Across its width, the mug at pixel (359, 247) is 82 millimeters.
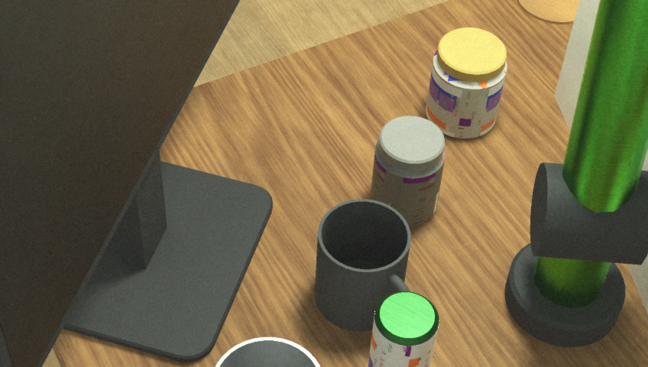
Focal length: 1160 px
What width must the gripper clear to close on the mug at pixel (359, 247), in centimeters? According to the information above, 8.2cm.
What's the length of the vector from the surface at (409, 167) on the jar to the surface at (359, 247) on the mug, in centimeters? Straight line: 9.2cm.
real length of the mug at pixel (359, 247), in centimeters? 12.5cm end to end.
